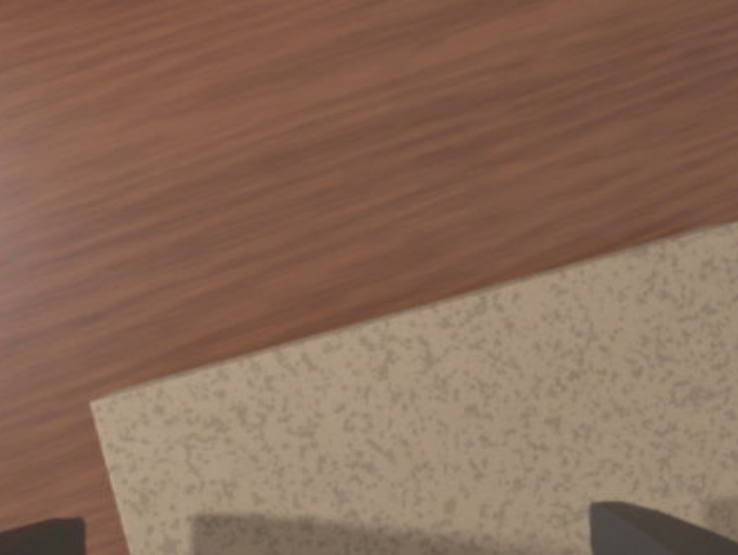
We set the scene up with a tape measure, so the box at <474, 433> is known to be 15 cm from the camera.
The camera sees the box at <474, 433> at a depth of 15 cm.
